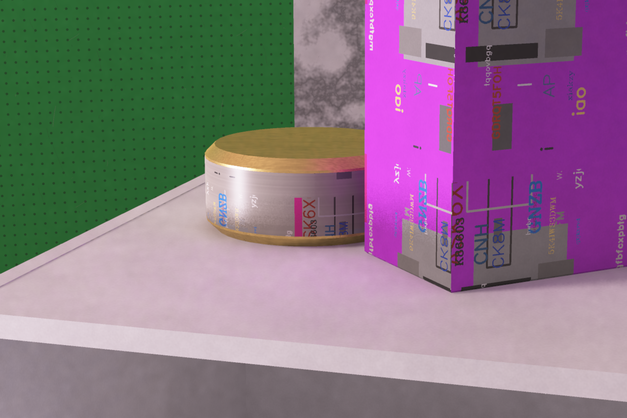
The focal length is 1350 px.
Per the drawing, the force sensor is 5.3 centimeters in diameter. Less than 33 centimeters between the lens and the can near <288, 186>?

no

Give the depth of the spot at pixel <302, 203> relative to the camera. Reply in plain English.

Approximately 52 centimeters.

